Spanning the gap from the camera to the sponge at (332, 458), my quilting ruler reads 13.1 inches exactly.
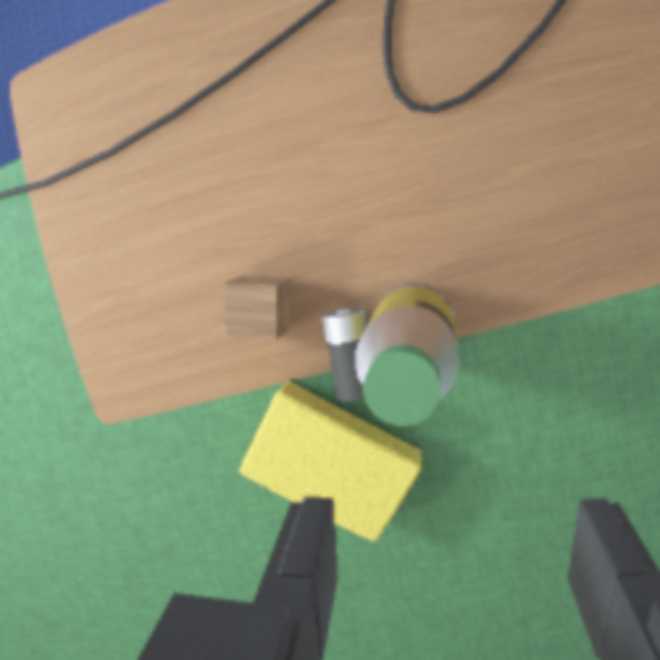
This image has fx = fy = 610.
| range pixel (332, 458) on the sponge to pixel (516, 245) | 6.1 inches. |
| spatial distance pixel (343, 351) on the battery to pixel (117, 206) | 6.6 inches. |
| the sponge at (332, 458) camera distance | 13.1 inches. |
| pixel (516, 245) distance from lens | 12.5 inches. |
